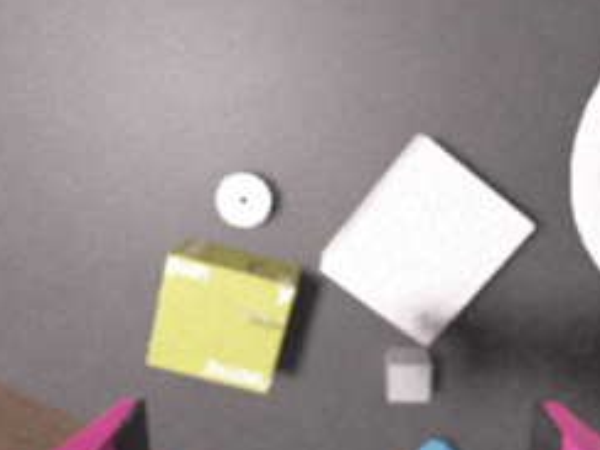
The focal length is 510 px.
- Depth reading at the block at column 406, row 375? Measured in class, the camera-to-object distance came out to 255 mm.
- The stated value is 255 mm.
